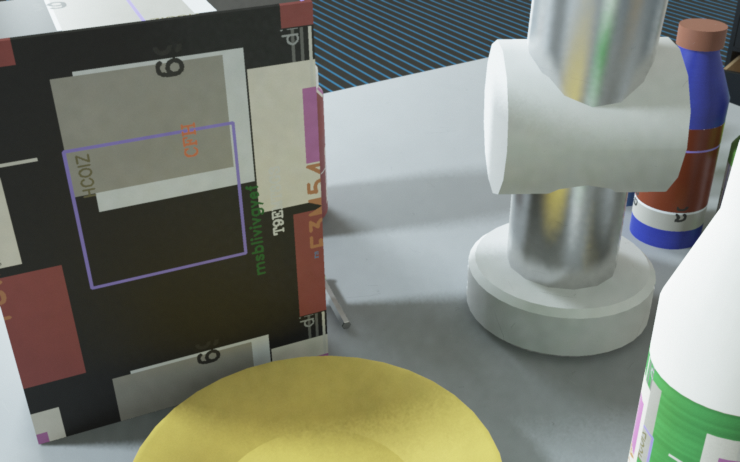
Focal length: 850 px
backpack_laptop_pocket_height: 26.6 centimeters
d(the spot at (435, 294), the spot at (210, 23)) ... 25.5 centimeters
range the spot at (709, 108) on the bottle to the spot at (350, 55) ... 310 centimeters
